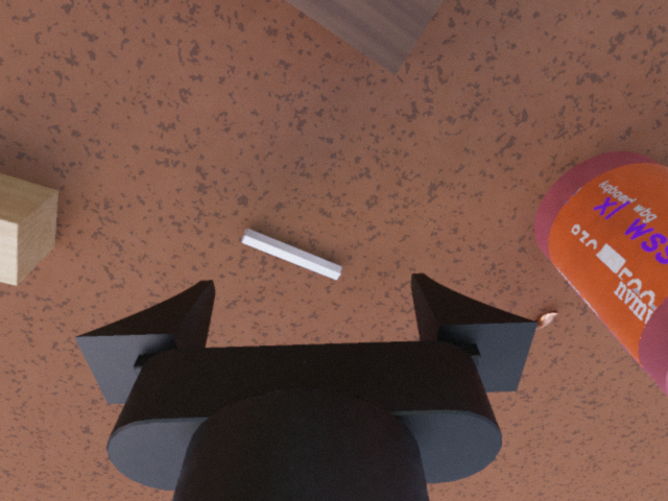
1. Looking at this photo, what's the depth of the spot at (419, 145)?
18.4 centimetres.
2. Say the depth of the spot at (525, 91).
17.4 centimetres.
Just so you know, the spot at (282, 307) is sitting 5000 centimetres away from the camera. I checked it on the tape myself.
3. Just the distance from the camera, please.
It looks closer to 22.8 centimetres, so I'd double-check that 5000 centimetres.
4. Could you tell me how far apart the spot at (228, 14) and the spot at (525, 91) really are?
12 centimetres.
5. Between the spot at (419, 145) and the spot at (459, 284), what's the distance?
8.1 centimetres.
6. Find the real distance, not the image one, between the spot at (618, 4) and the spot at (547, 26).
2.6 centimetres.
